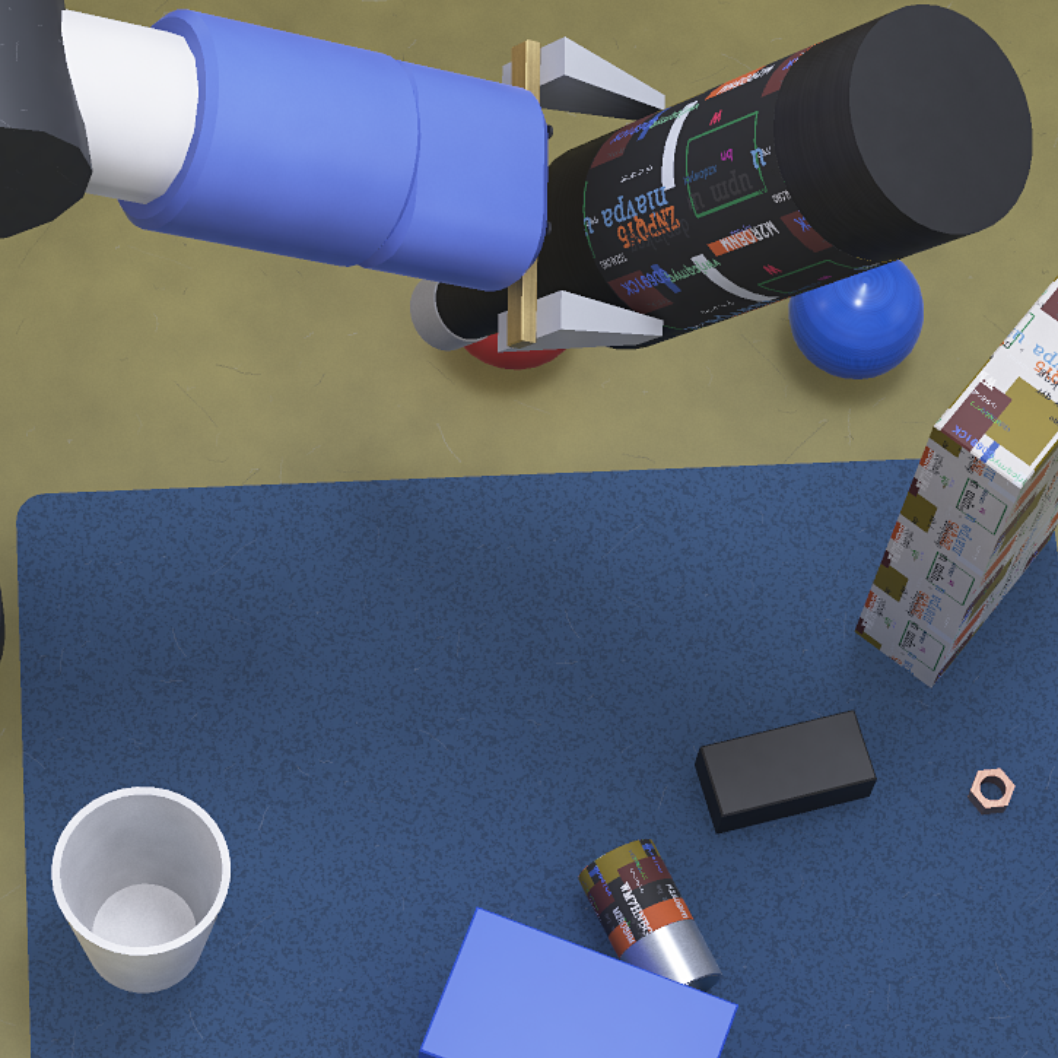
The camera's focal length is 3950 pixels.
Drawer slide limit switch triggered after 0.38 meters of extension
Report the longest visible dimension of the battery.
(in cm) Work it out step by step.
Depth ≈ 153.2 cm
Endpoints: (610, 851), (678, 981)
Size in pixels = √((678 - 610)² + (981 - 851)²) = 147 px
True size = depth × size in pixels / focal length = 153.2 × 147 / 3950 = 5.7 cm
